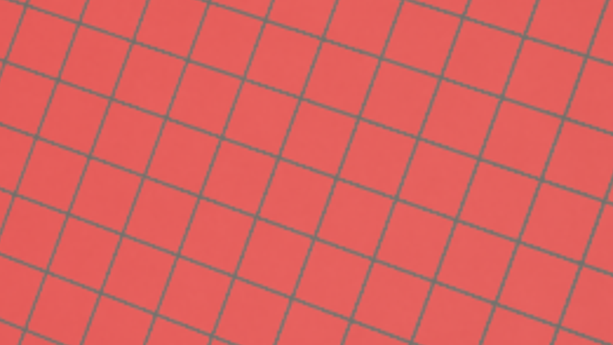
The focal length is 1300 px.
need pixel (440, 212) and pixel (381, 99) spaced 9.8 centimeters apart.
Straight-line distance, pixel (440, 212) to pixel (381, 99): 3.3 centimeters.
